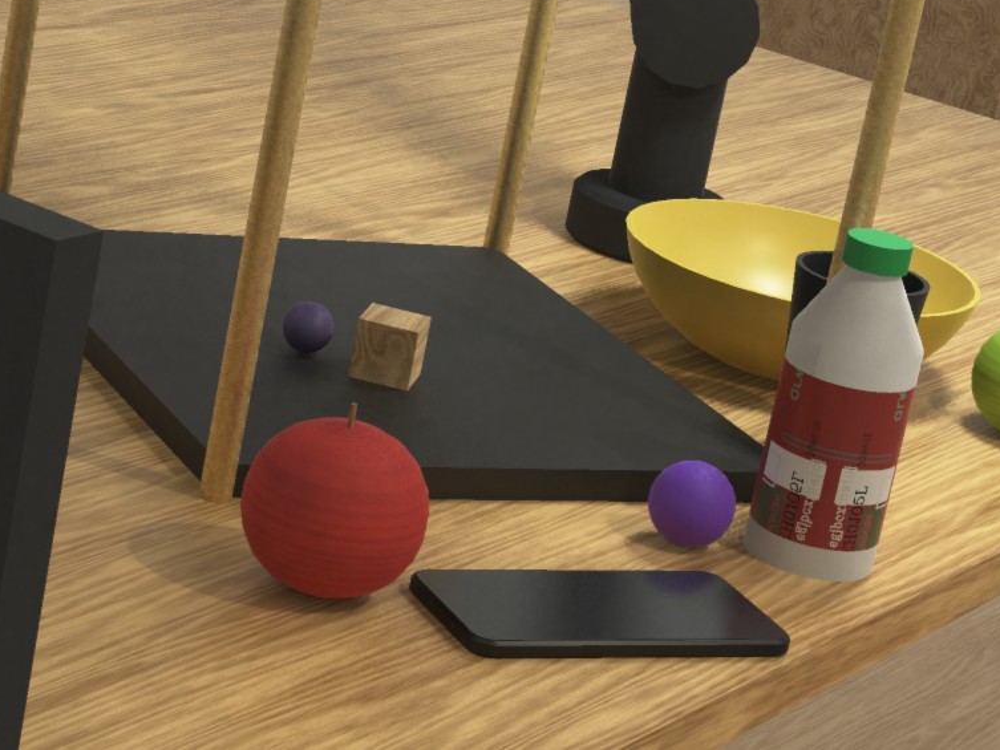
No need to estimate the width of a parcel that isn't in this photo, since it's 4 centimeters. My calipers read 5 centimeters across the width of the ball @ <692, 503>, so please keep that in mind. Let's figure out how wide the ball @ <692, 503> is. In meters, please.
0.05m

